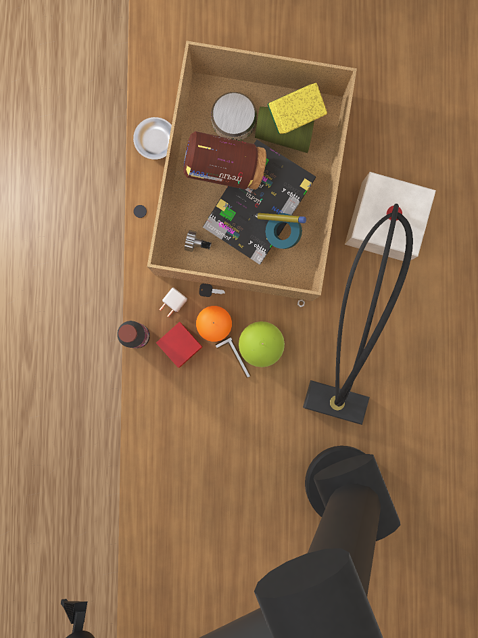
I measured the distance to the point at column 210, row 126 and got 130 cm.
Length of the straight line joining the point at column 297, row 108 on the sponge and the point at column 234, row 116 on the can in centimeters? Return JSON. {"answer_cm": 14.2}
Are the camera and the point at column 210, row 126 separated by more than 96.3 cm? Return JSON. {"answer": true}
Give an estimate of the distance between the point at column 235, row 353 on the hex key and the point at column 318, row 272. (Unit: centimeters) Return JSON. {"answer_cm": 21.4}
